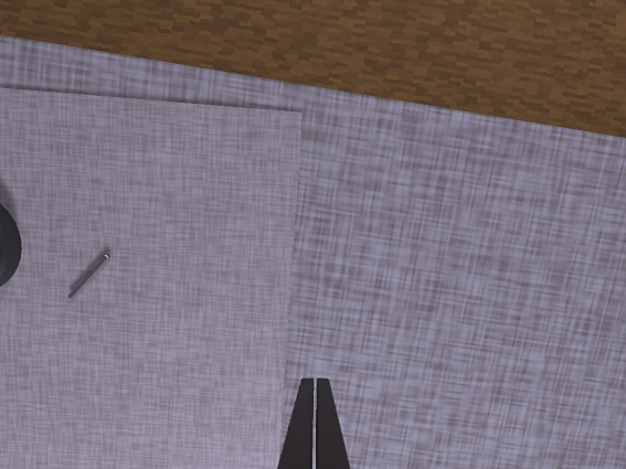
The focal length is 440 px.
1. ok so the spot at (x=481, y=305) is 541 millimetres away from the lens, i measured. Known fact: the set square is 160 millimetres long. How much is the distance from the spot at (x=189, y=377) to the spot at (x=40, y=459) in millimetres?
222
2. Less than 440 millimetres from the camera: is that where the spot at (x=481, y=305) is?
No
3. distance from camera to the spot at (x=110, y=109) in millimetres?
509
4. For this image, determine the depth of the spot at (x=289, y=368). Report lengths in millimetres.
552
